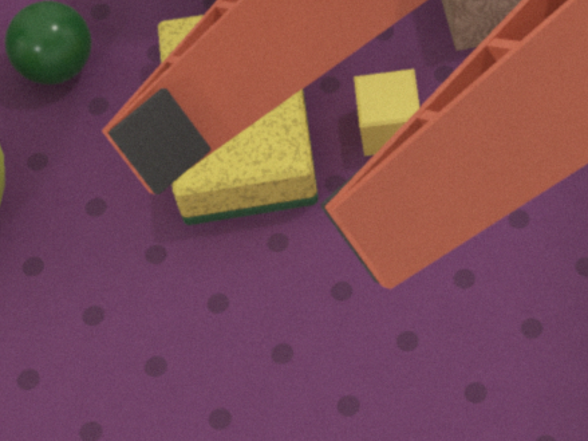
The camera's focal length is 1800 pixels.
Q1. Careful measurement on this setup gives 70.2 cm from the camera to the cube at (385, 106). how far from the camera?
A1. 70.2 cm

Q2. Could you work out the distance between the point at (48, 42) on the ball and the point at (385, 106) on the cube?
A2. 13.6 cm

